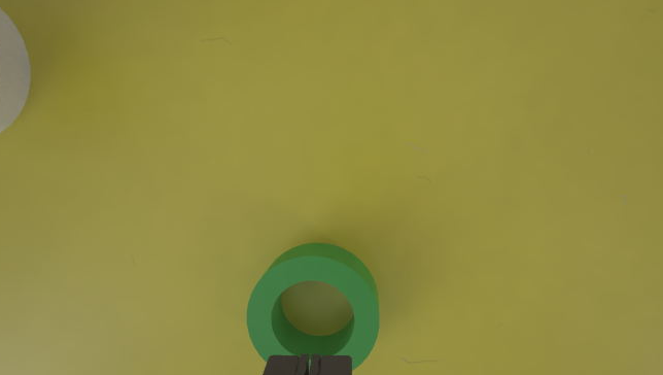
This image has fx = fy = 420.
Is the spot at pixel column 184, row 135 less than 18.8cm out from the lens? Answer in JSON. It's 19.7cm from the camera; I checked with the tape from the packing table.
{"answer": false}

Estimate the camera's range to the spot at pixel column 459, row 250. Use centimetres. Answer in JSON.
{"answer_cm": 19.2}

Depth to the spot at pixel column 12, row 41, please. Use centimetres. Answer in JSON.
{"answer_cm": 19.2}

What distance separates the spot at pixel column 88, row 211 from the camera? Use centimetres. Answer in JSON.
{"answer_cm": 20.6}

